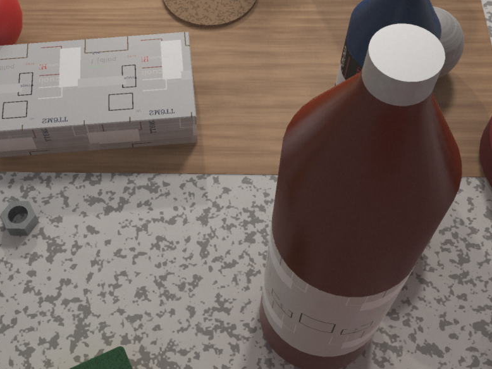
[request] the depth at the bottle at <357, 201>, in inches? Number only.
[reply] 12.5
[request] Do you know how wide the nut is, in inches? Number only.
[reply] 1
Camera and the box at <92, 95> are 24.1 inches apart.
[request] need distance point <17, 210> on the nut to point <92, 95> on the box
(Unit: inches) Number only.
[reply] 4.6
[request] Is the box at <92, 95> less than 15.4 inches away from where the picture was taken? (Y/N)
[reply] N.
